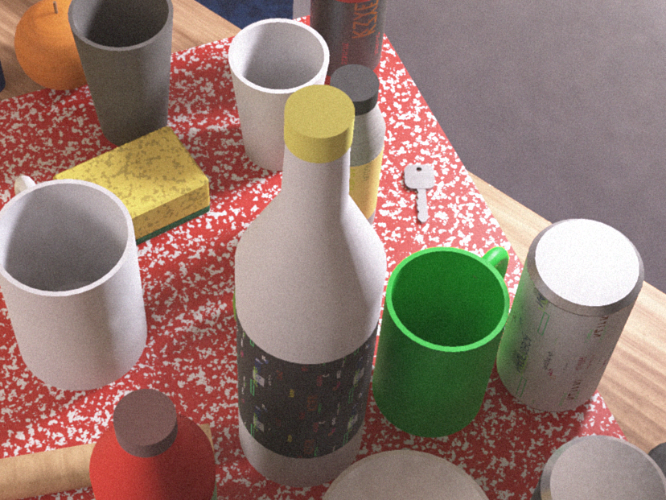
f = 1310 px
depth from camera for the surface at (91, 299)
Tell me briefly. Around 73.4 centimetres.
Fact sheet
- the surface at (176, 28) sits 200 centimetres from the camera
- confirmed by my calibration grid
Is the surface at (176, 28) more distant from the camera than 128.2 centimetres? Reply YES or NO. YES
